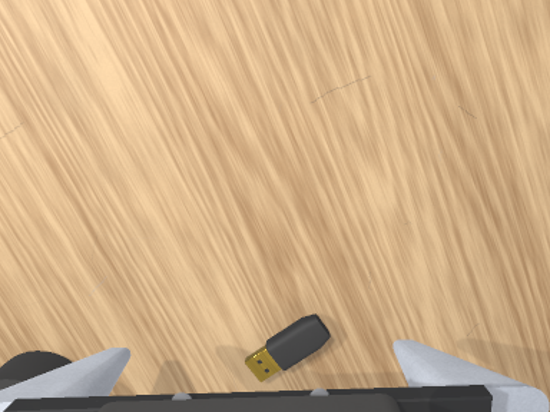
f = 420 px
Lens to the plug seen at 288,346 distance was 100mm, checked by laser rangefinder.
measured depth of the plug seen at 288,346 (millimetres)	100
